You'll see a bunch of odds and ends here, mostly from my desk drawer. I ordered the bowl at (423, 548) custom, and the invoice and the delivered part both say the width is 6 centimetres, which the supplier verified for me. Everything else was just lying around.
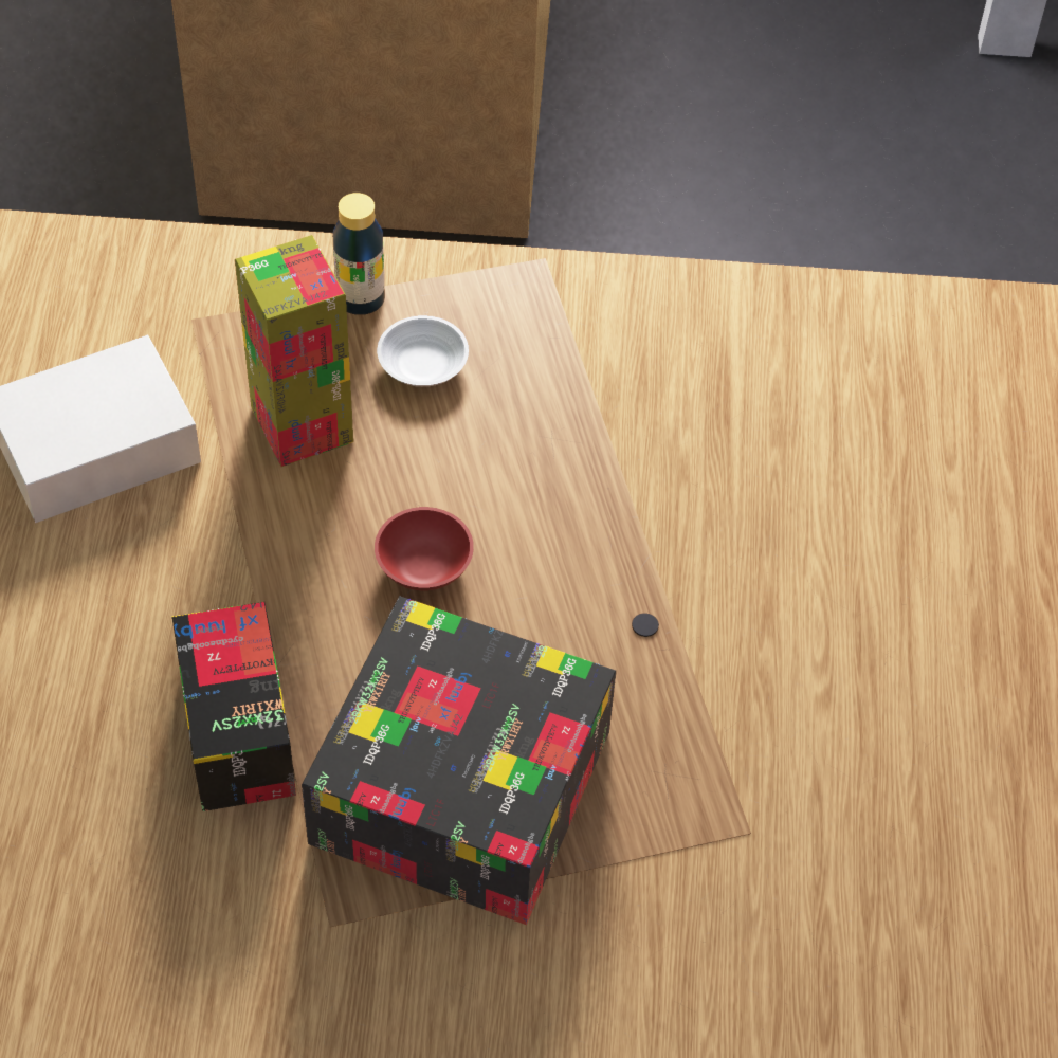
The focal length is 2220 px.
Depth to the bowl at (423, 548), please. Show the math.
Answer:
Physical size = 6.0 cm (from the question)
Edges: (375, 548), (473, 548)
Apparent size = 473 - 375 = 98 px
Distance from the camera = focal length * physical size / apparent size = 2220 * 6.0 / 98 = 135.9 cm
